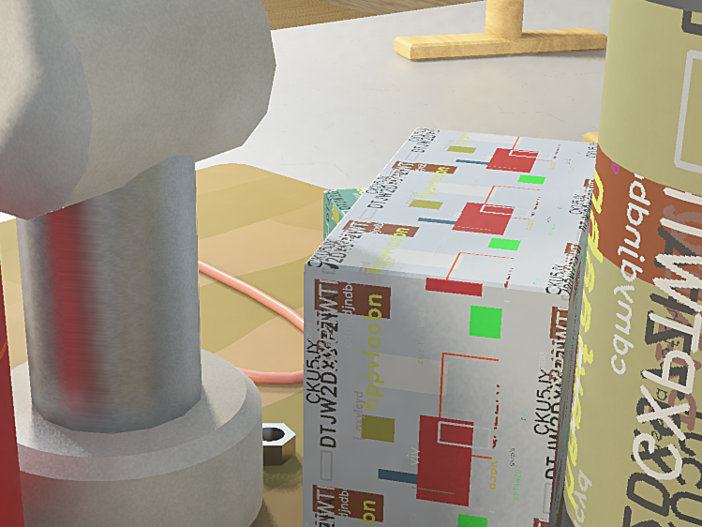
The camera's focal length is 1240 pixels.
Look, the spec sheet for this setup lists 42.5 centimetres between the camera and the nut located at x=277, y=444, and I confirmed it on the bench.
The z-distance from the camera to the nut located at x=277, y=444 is 42.5 centimetres.
